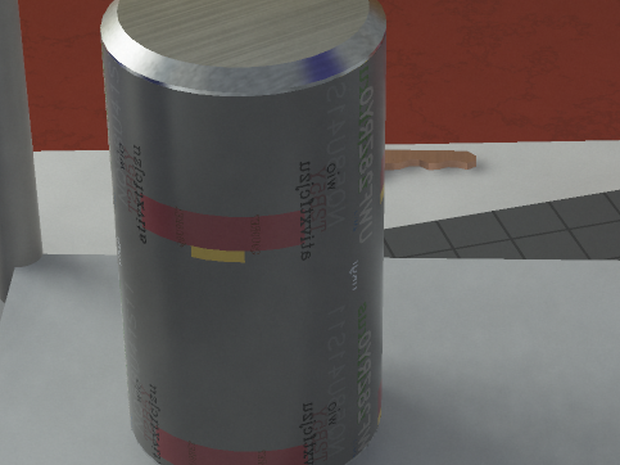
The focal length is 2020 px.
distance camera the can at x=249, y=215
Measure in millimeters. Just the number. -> 456
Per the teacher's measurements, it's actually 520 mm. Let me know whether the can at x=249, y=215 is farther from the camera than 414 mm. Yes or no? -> yes
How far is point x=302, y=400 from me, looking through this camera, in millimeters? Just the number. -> 557
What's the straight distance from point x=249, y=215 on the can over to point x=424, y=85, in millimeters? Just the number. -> 1906
